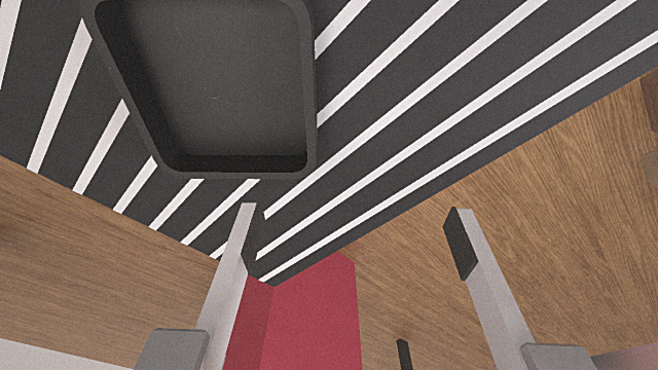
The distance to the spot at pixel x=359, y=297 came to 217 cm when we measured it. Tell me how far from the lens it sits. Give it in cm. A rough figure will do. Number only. 217
